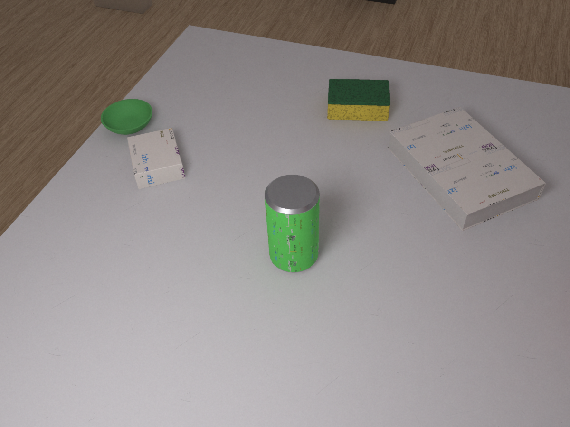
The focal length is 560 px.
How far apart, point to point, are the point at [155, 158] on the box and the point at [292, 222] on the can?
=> 0.295 m.
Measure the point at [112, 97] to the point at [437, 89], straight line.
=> 1.433 m.
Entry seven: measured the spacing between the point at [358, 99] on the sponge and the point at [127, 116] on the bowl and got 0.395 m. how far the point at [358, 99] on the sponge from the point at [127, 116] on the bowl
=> 0.395 m.
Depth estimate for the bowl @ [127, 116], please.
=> 0.968 m.
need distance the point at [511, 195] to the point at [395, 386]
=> 0.322 m.
